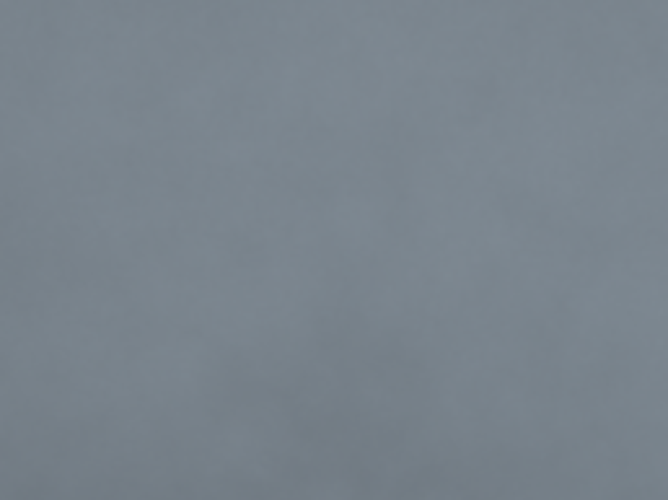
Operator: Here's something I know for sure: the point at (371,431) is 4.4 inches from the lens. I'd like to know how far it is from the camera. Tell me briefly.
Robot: 4.4 inches from the camera.
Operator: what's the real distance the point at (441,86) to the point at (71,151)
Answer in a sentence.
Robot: I get 1.4 inches.
